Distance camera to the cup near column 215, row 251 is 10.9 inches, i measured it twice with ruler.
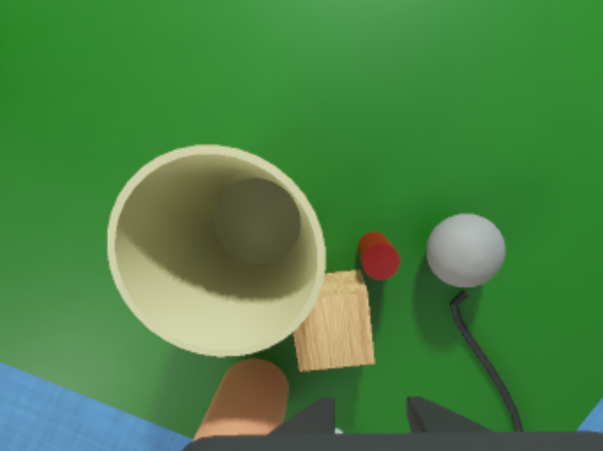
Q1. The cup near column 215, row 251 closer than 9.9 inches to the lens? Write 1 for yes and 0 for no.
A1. 0

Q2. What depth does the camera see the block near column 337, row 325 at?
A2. 9.6 inches

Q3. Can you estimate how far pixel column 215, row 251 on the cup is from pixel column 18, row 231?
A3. 6.4 inches

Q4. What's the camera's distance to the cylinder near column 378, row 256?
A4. 9.6 inches

